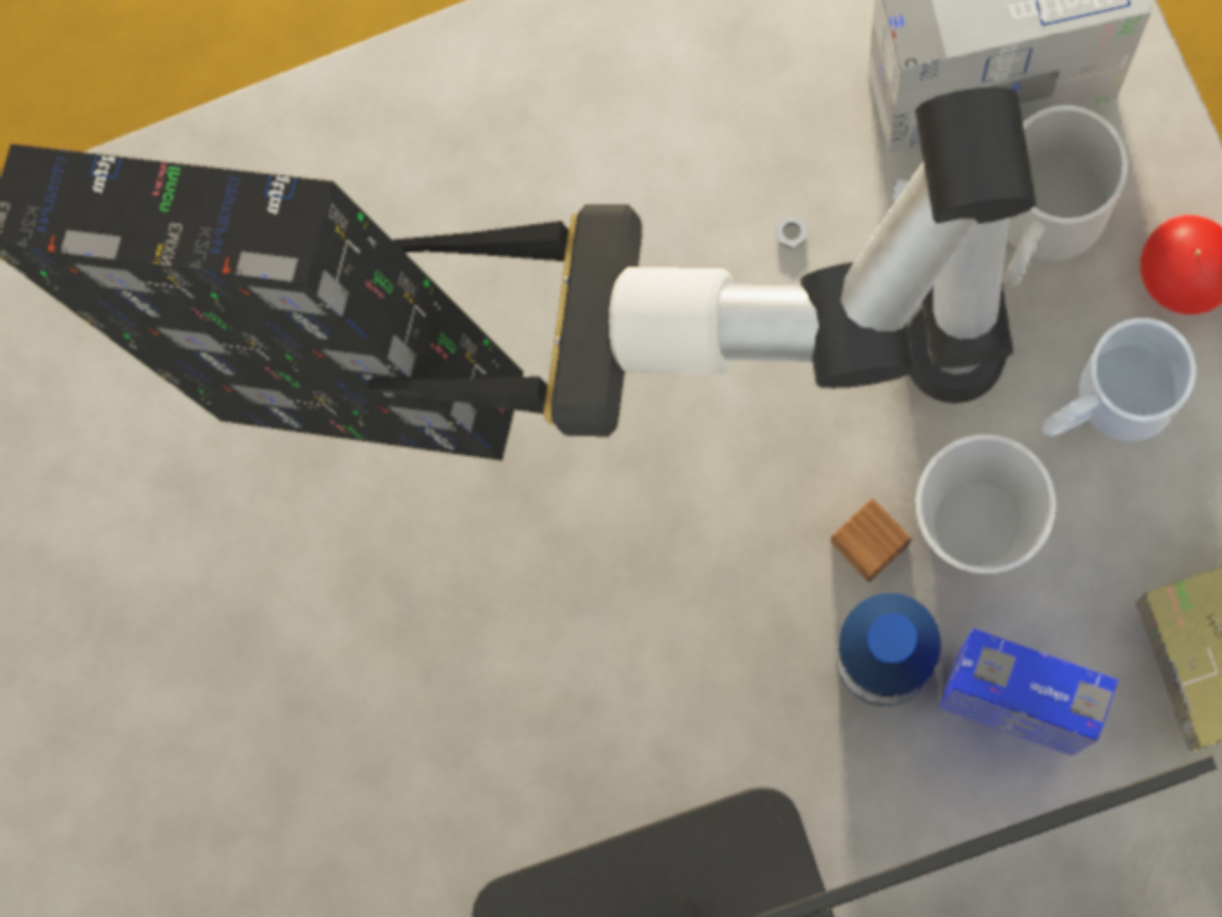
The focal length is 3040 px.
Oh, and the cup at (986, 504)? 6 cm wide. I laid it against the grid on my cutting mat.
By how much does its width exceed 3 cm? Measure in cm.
3 cm
